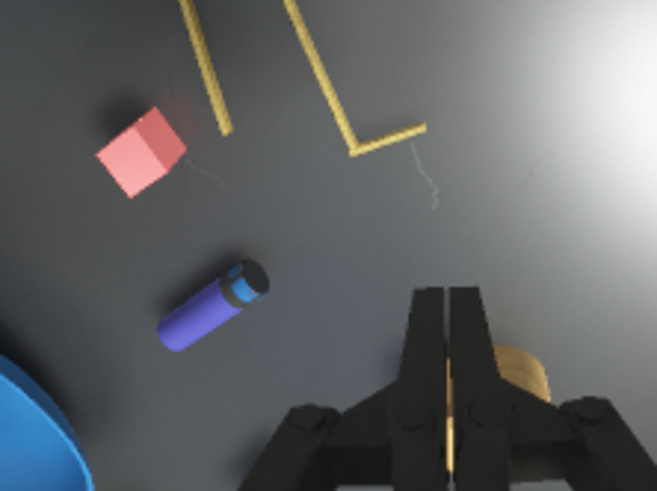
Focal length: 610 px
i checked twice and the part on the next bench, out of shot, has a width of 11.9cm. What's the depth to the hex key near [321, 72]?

roughly 17.7cm

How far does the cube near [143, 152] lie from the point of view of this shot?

roughly 18.4cm

